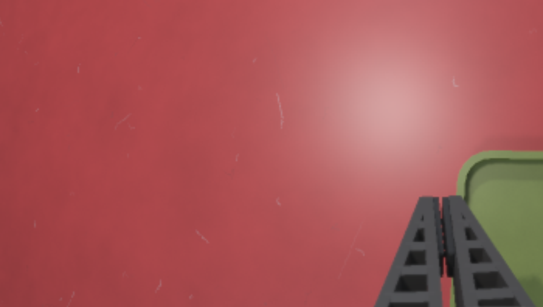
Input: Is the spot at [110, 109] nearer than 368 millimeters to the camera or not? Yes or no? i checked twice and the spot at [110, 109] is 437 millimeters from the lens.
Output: no
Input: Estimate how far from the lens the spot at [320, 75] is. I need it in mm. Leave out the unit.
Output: 351
